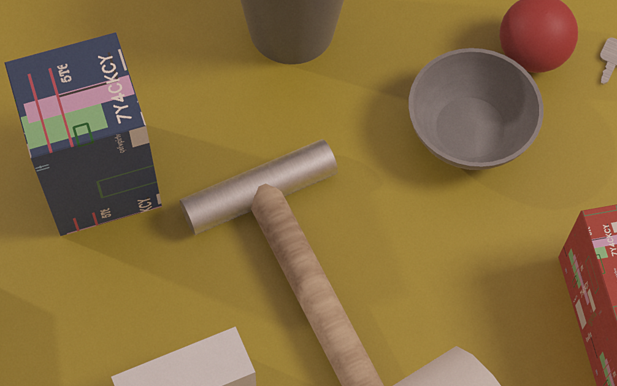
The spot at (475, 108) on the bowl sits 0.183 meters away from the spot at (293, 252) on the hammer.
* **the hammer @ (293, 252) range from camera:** 0.894 meters
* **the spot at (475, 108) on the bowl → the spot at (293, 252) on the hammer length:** 0.183 meters
